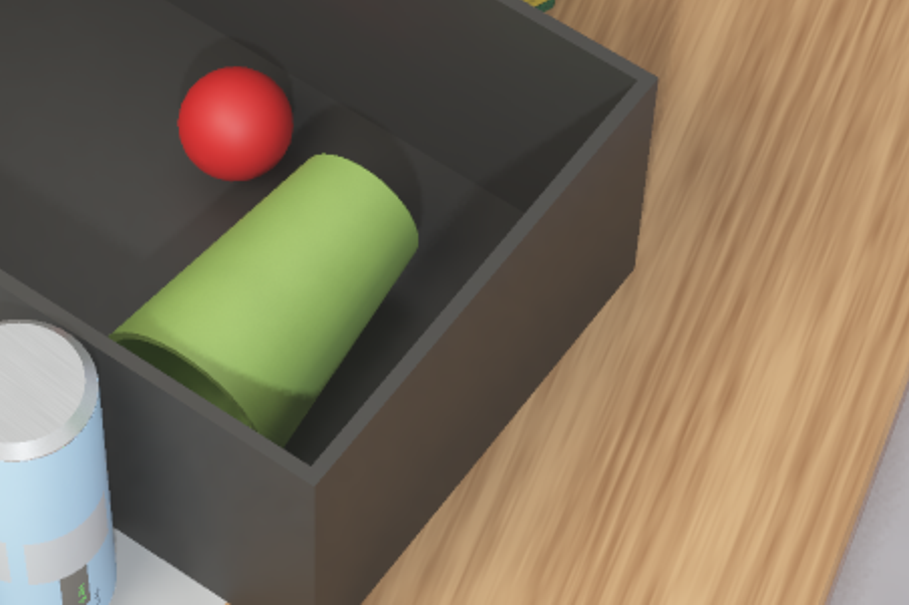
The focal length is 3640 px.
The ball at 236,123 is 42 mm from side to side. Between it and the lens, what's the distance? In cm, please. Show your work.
Physical span = 4.2 cm (given)
Edges: (179, 123), (292, 123)
Span in the image = 292 - 179 = 113 px
Depth = focal length × physical span / span in the image = 3640 × 4.2 / 113 = 135.3 cm
